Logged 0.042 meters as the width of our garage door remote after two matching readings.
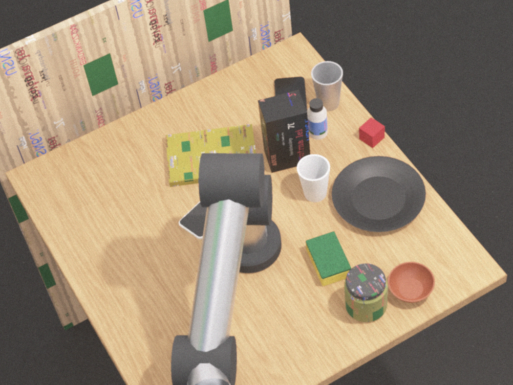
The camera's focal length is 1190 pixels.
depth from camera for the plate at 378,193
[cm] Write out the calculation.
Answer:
Actual size ≈ 20.0 cm
Edges: (331, 194), (425, 194)
Size in the image = 425 - 331 = 94 px
Depth = focal length * actual size / size in the image = 1190 * 20.0 / 94 = 253.2 cm
